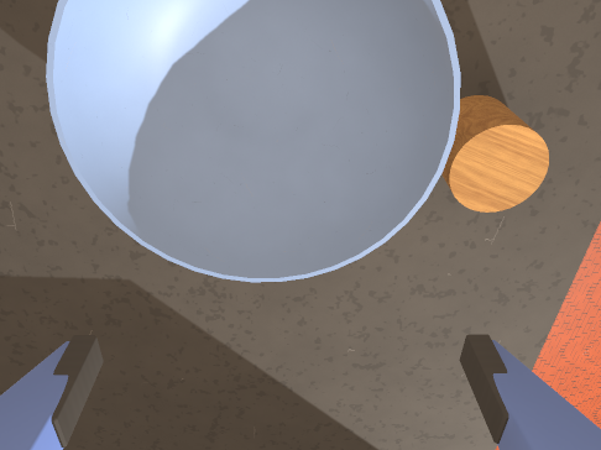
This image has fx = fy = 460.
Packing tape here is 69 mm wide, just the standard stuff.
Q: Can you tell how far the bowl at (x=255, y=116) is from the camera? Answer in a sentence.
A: The depth is 286 mm.
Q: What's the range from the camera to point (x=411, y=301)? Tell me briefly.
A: 375 mm or so.
